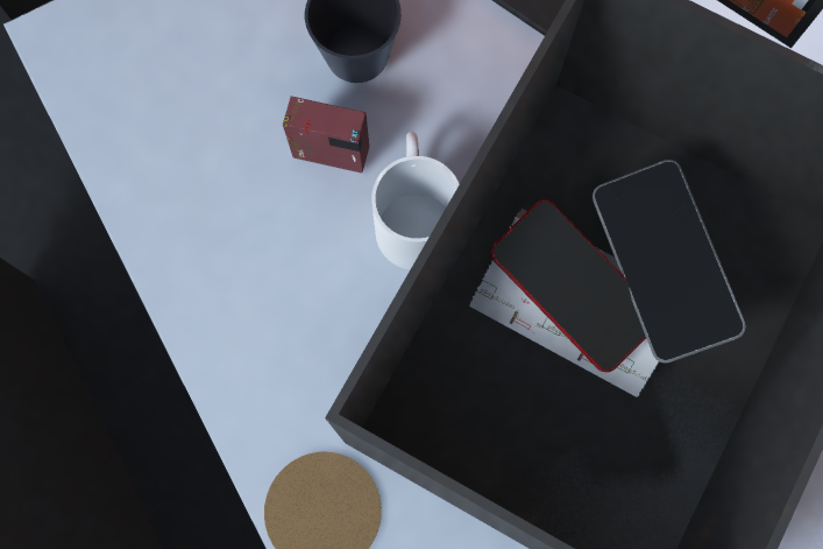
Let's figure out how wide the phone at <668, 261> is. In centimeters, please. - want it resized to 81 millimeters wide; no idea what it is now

~7.4 cm

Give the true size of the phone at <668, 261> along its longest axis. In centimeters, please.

~15.7 cm

